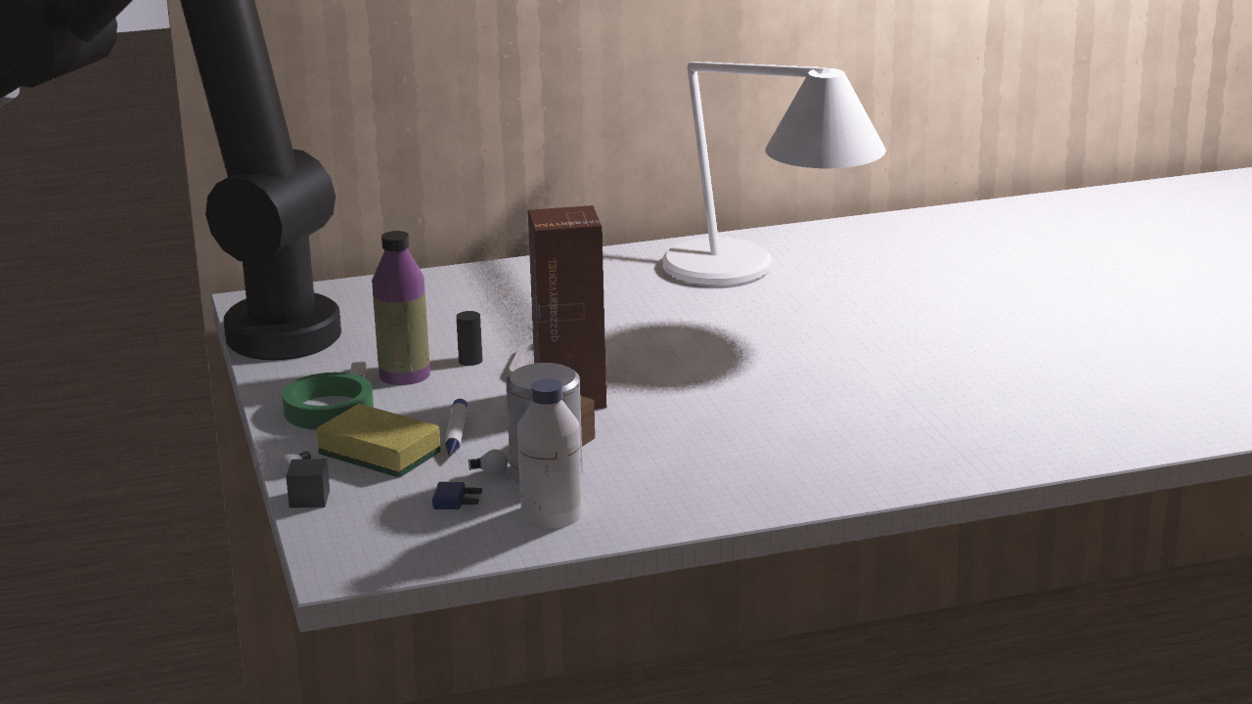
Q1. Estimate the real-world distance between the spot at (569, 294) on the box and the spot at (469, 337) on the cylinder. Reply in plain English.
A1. Around 0.2m, point to point.

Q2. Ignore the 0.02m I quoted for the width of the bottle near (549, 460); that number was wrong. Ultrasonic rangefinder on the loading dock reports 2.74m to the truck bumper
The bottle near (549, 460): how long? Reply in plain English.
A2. Around 0.15m long.

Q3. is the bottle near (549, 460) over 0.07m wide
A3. no

